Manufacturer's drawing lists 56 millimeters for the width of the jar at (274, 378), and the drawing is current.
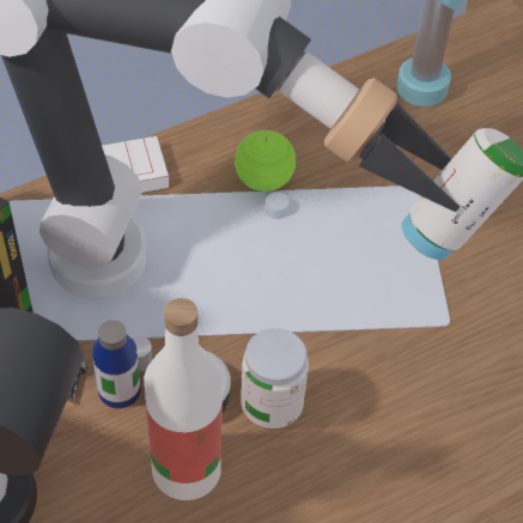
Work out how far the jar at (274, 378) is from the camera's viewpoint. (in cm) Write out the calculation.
Actual size ≈ 5.6 cm (given)
Edges: (242, 375), (305, 381)
Size in the image = √((305 - 242)² + (381 - 375)²) = 63 px
Focal length ≈ 1140 px
Distance from the camera = focal length × actual size / size in the image = 1140 × 5.6 / 63 = 101.3 cm
